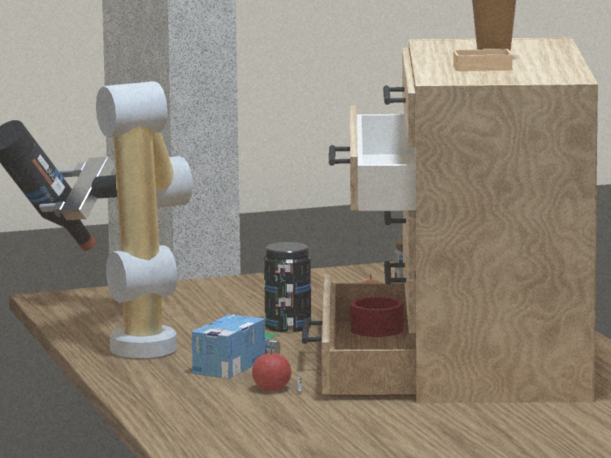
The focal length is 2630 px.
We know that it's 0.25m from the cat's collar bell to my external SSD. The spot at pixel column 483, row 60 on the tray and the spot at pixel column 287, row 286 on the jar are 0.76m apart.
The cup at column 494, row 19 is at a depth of 5.21m.
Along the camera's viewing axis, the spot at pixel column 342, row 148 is 5.37m out.
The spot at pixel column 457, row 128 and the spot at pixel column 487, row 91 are 0.09m apart.
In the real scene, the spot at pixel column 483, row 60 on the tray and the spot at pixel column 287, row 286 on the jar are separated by 0.76m, point to point.
